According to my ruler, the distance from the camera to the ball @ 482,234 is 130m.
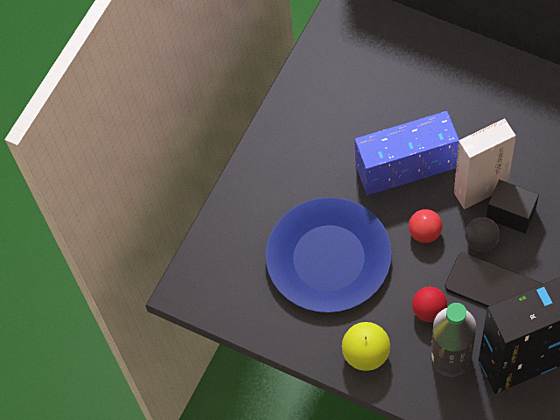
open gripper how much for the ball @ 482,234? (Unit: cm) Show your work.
130m can't be right, so I'll go by the picture.
Depth ≈ 235.0 cm
Edges: (465, 234), (499, 234)
Size in pixels = 499 - 465 = 34 px
Focal length ≈ 1440 px
True size = depth × size in pixels / focal length = 235.0 × 34 / 1440 = 5.5 cm
